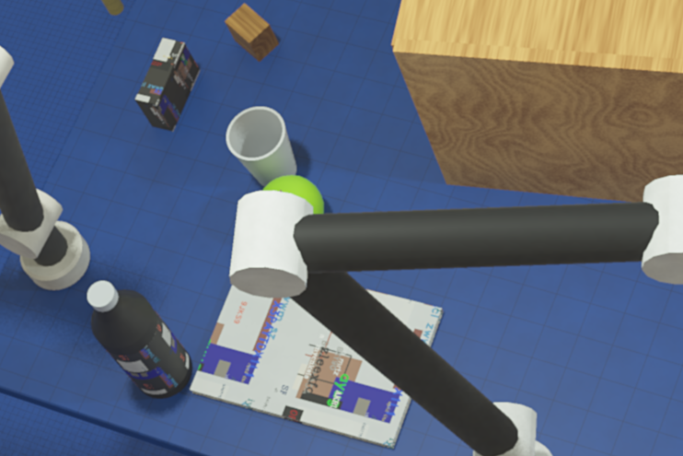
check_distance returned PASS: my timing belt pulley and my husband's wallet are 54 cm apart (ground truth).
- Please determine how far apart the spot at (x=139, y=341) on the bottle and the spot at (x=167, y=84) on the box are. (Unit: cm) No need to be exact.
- Approx. 38 cm
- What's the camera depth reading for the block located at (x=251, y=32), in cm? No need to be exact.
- Approx. 244 cm
